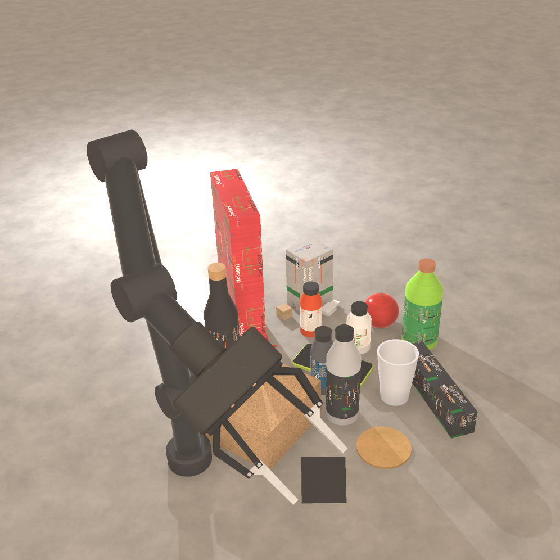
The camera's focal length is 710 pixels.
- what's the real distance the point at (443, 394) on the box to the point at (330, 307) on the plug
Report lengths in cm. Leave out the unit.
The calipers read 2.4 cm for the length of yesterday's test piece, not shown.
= 35
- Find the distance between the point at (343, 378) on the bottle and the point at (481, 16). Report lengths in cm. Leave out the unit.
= 290.3
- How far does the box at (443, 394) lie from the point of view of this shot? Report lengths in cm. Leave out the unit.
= 118.5
